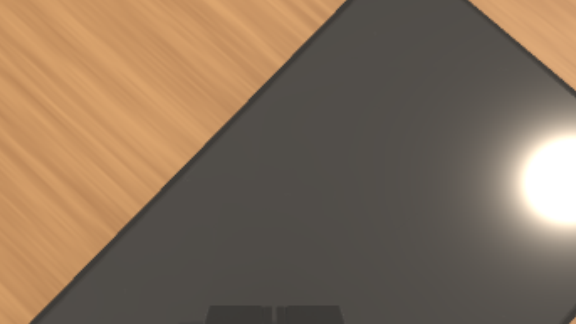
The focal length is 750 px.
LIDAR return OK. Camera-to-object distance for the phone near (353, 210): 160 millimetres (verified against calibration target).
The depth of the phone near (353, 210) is 160 millimetres.
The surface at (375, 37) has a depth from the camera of 167 millimetres.
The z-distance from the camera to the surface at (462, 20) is 167 millimetres.
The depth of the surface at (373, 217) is 160 millimetres.
